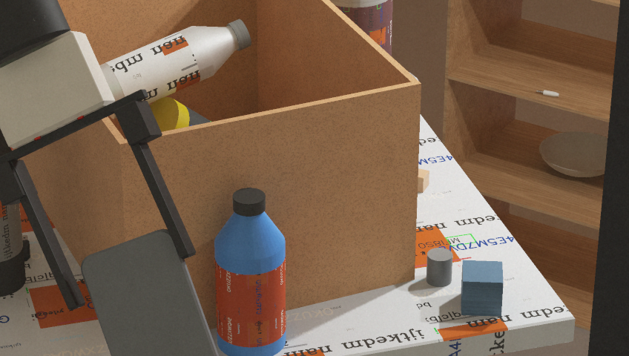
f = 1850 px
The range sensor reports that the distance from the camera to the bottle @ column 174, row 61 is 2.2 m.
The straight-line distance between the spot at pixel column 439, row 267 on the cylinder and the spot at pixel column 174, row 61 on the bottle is 0.4 m.
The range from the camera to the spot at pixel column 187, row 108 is 2.2 m.
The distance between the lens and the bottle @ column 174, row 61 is 2.2 m.
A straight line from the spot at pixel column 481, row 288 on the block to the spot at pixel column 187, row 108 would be 0.4 m long.
